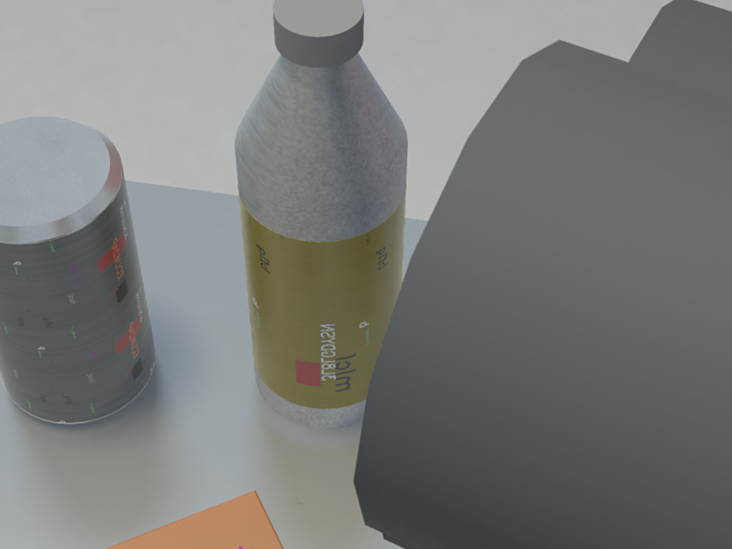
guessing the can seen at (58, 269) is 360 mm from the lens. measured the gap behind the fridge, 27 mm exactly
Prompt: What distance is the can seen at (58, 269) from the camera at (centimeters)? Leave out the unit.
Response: 49.6

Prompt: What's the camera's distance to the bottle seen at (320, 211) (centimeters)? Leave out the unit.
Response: 47.1

